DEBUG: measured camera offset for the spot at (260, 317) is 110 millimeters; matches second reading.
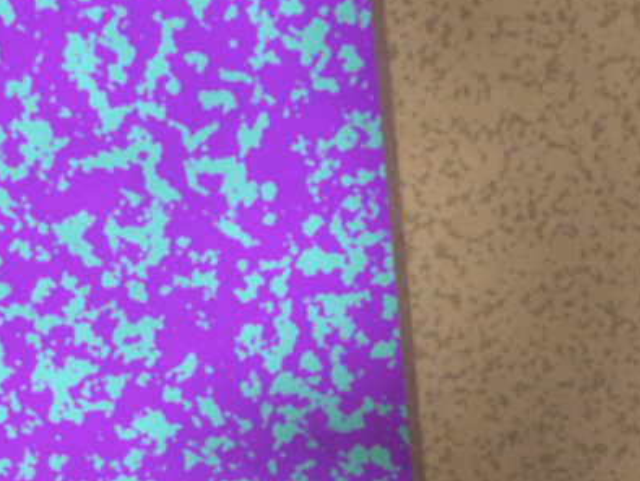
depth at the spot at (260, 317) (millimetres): 110
